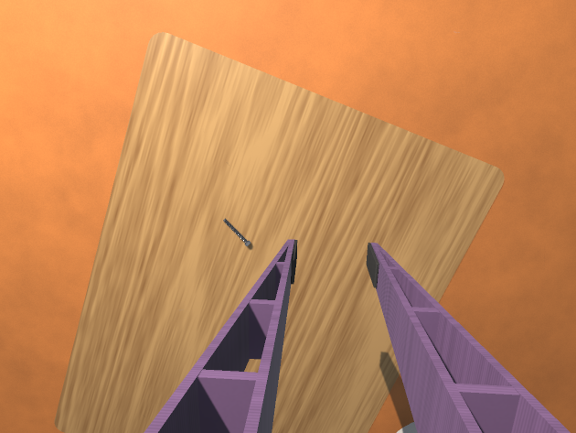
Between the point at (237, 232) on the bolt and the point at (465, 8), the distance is 22 centimetres.
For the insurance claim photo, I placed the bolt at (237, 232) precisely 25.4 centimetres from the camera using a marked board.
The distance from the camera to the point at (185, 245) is 26.2 centimetres.
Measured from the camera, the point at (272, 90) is 22.7 centimetres away.
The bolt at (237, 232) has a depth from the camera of 25.4 centimetres.
